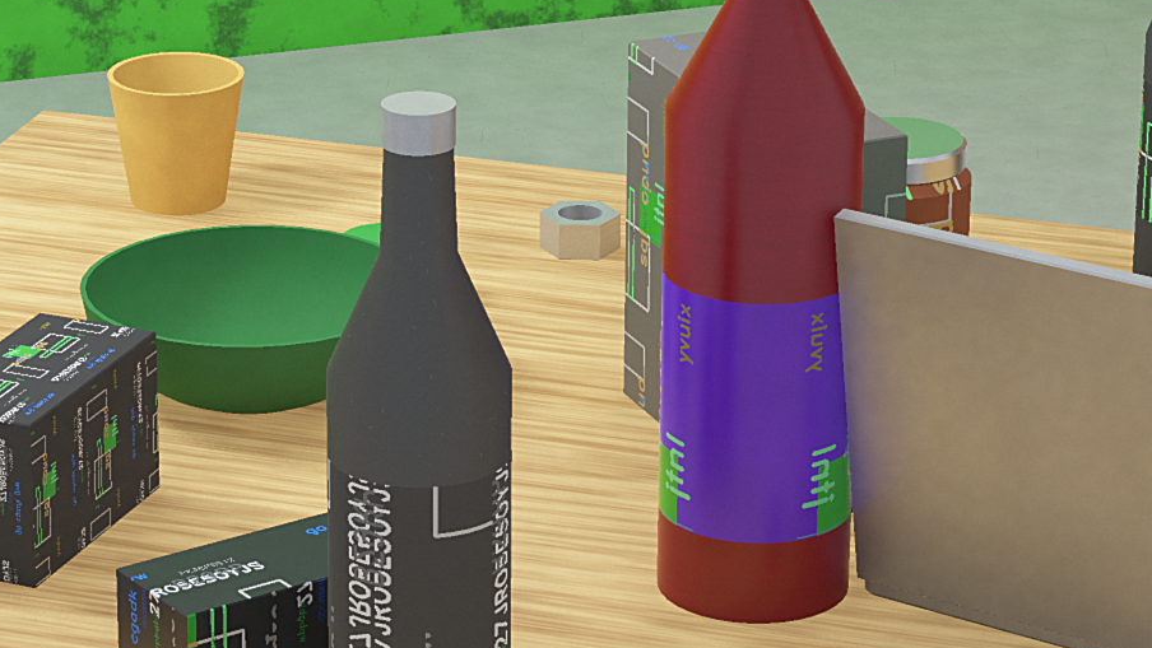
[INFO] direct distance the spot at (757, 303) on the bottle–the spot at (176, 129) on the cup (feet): 2
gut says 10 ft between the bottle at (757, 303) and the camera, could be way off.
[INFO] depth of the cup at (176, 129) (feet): 9
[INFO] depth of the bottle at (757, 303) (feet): 7
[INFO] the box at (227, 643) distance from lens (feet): 6
